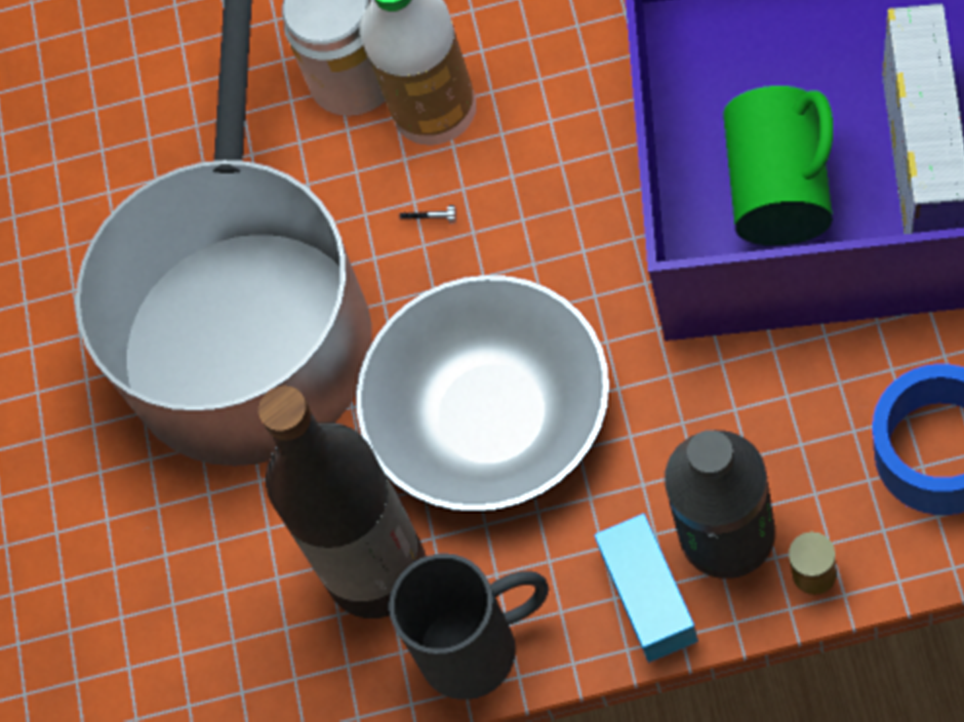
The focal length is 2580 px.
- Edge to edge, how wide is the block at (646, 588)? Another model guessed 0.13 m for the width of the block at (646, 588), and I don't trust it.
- Approximately 0.04 m.
